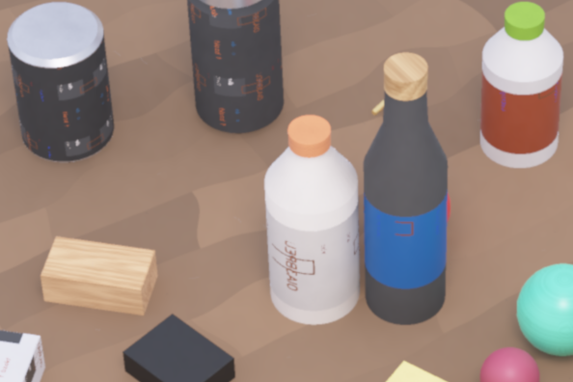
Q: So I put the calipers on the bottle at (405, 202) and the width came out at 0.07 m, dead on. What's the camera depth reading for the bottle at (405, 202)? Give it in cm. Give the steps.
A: Actual size = 7.0 cm (as stated)
Endpoints: (364, 189), (447, 189)
Size in pixels = 447 - 364 = 83 px
Focal length: about 2560 px
Distance = focal length * actual size / size in pixels = 2560 * 7.0 / 83 = 215.9 cm
